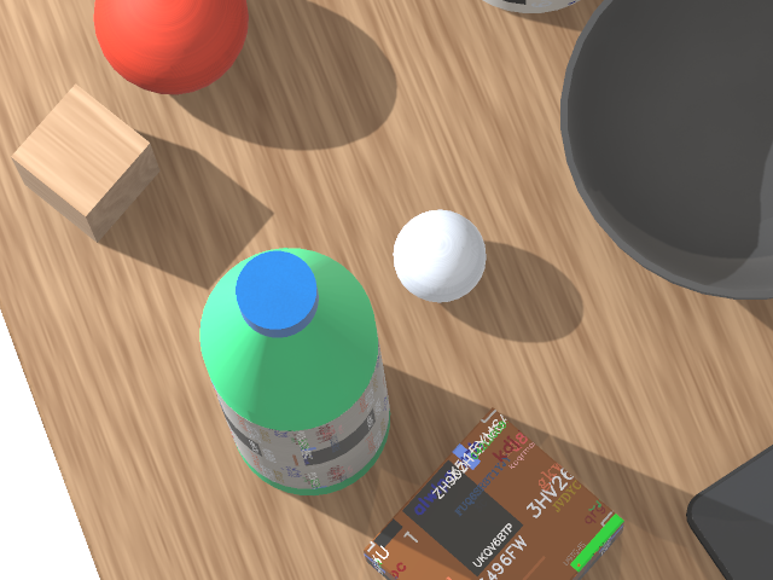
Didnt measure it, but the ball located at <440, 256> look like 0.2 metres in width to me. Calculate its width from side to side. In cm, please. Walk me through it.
Depth ≈ 147.5 cm
Opposite edges: (394, 256), (484, 256)
Span in the image = 484 − 394 = 90 px
Focal length ≈ 3460 px
Actual span = depth × span in the image / focal length = 147.5 × 90 / 3460 = 3.8 cm
